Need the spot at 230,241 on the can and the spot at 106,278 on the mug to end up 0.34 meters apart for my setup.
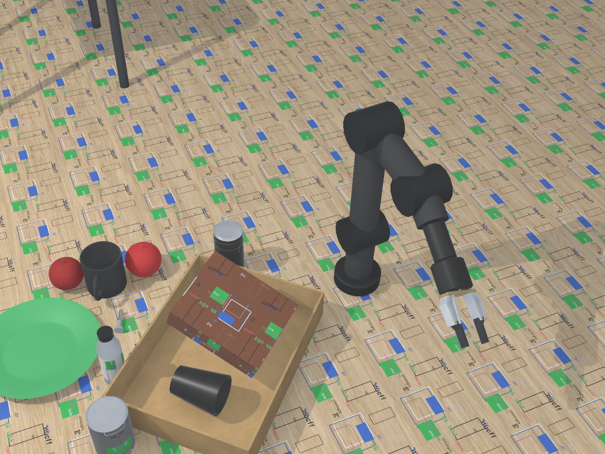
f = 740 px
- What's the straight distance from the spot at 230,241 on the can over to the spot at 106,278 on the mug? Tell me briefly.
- 0.28 meters
